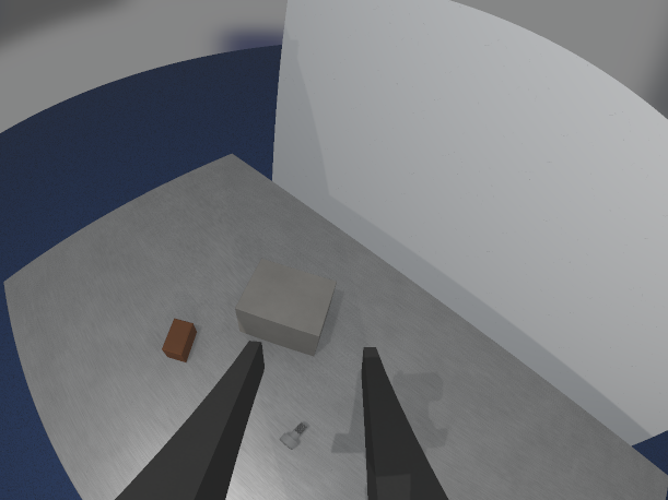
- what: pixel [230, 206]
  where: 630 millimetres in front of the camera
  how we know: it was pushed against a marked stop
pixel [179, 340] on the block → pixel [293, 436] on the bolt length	203 millimetres
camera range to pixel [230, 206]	630 millimetres
